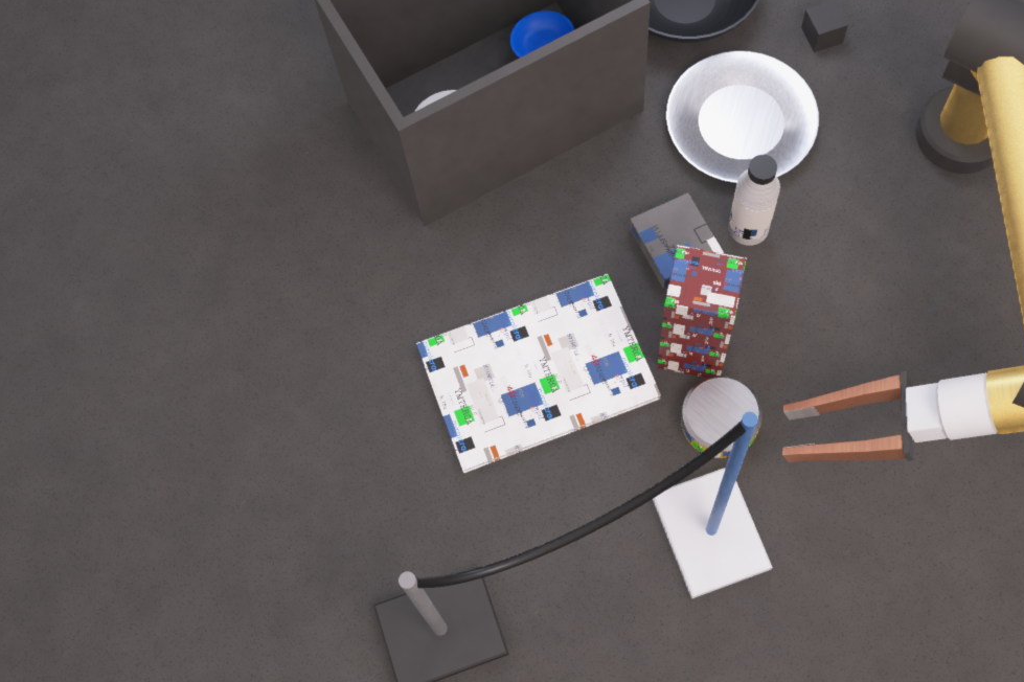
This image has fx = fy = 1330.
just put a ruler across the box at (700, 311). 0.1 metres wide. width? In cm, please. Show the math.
True span = 10.0 cm (given)
There's nothing to calculate: the width is 10.0 cm.
